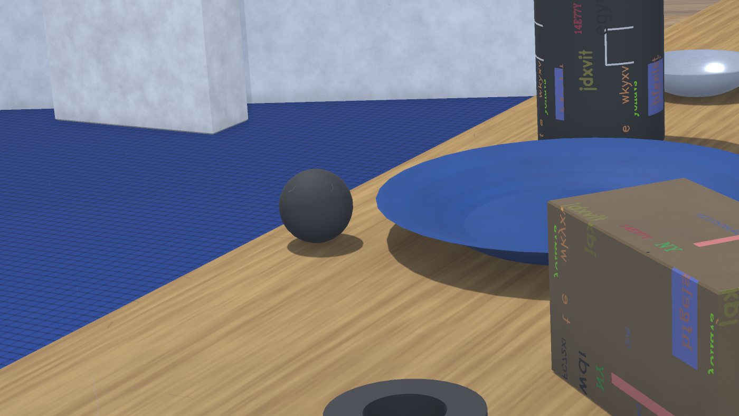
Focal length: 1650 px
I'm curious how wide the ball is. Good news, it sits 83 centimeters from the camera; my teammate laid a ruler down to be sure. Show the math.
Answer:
Distance from the camera = 83.0 cm (given)
Endpoints: (281, 217), (350, 194)
Size in pixels = sqrt((350 - 281)**2 + (217 - 194)**2) = 73 px
Physical size = distance from the camera * size in pixels / focal length = 83.0 * 73 / 1650 = 3.7 cm
